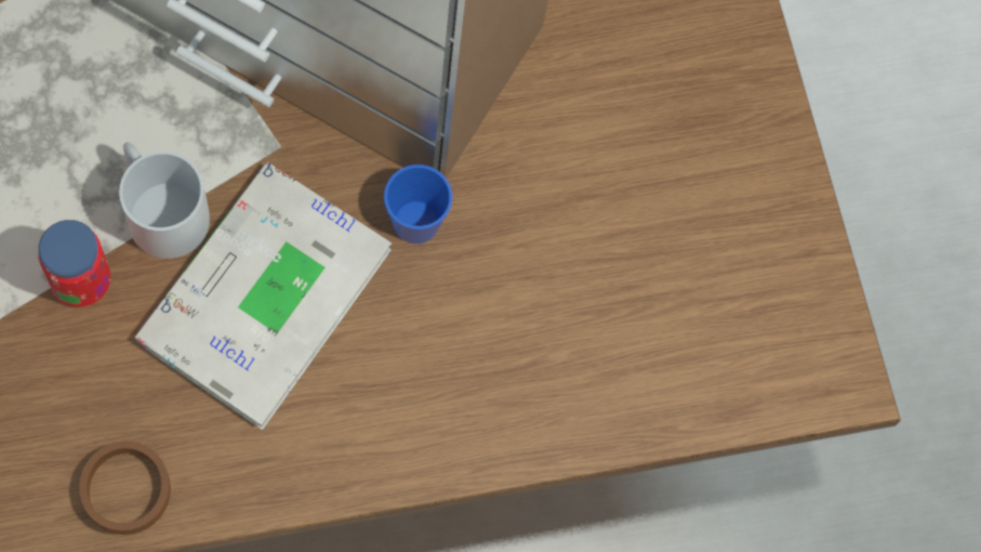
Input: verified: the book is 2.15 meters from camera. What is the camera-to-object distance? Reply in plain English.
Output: 2.15 meters from the camera.
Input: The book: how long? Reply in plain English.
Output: 0.24 meters end to end.
